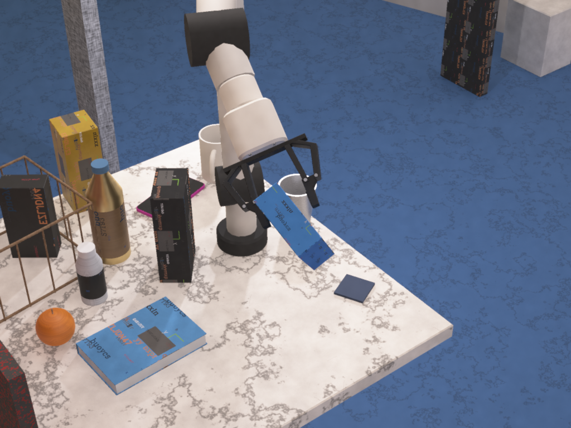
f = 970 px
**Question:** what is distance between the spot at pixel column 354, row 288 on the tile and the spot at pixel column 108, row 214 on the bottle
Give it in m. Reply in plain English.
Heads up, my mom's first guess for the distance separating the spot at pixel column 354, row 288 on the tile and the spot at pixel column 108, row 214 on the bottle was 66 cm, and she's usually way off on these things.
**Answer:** It comes to 0.45 meters.

